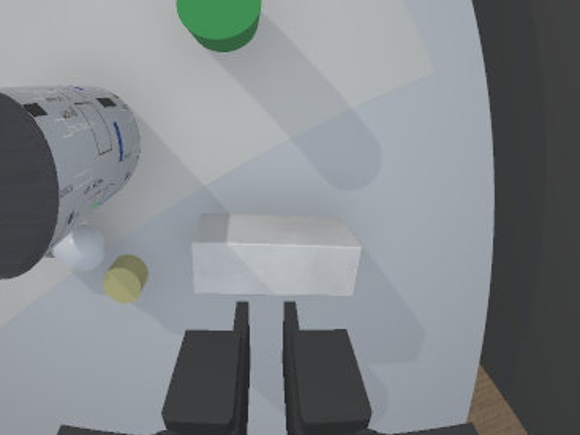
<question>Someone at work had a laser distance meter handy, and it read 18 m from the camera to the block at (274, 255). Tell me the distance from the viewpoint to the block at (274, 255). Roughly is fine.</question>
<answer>About 18 cm, going by the photo. Is 18 m a typo?</answer>
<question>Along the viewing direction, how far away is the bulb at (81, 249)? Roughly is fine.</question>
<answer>19 cm</answer>
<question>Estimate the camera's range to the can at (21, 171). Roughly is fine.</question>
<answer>9 cm</answer>
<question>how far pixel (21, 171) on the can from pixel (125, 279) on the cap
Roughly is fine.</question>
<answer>13 cm</answer>
